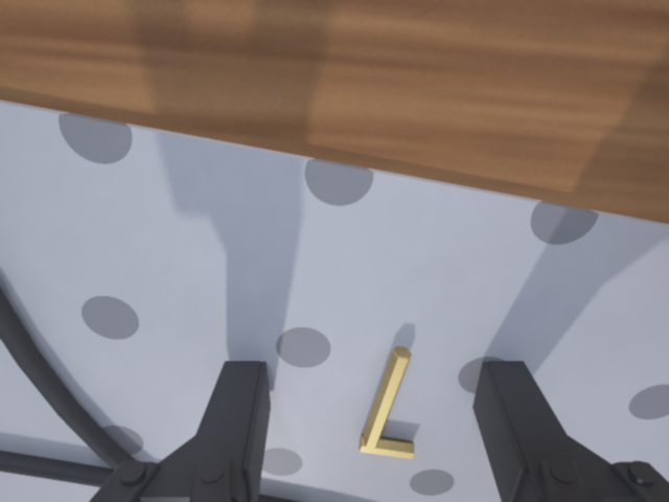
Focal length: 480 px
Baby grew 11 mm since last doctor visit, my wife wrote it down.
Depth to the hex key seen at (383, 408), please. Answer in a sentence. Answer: The hex key seen at (383, 408) has a depth from the camera of 125 mm.
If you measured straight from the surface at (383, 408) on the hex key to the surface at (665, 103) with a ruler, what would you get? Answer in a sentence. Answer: The Euclidean distance from the surface at (383, 408) on the hex key to the surface at (665, 103) measures 91 mm.
